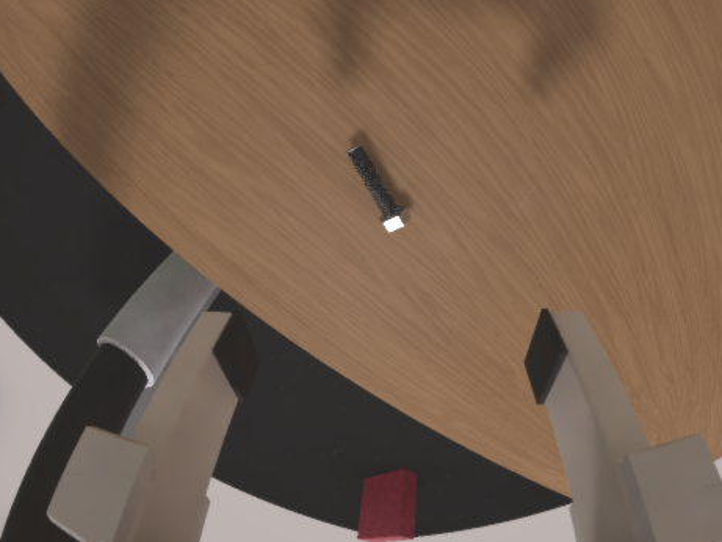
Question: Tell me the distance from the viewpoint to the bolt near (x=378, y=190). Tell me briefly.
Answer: The camera sees the bolt near (x=378, y=190) at a depth of 17.5 cm.

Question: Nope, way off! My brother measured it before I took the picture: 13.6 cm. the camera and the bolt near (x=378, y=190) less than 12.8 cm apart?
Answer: No.

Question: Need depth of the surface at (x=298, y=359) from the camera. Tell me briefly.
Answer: Seen from the camera, the surface at (x=298, y=359) lies at a depth of 127.9 cm.

